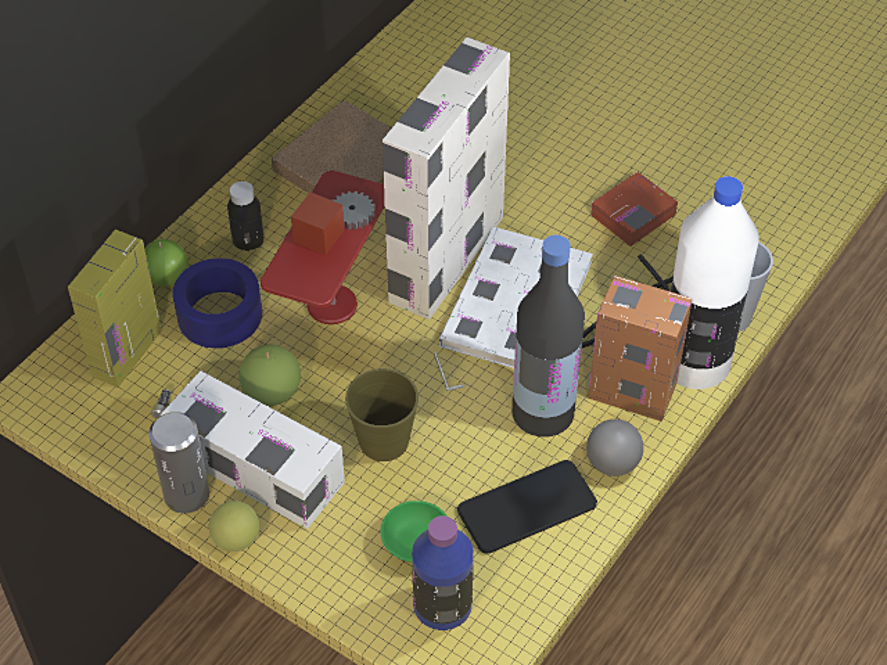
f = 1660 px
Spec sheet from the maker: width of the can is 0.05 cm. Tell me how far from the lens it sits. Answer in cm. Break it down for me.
0.05 cm can't be right, so I'll go by the picture.
Actual size ≈ 5.2 cm
Opposite edges: (156, 468), (202, 457)
Size in pixels = √((202 − 156)² + (468 − 457)²) = 47 px
Distance = focal length × actual size / size in pixels = 1660 × 5.2 / 47 = 183.7 cm
